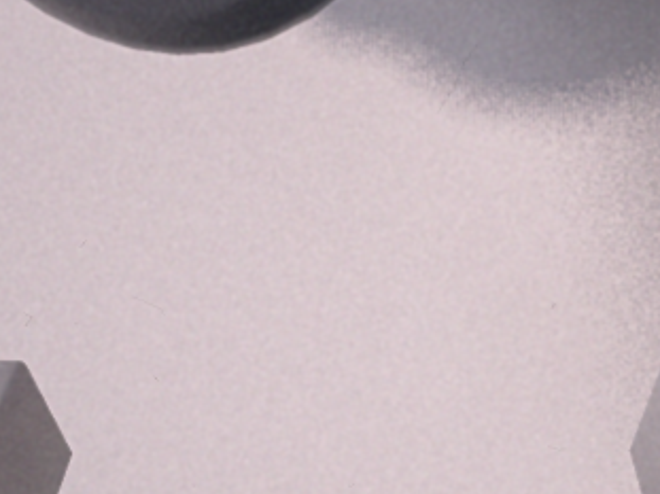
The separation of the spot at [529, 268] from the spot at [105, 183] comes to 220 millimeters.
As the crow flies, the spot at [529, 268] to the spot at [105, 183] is 220 millimeters.
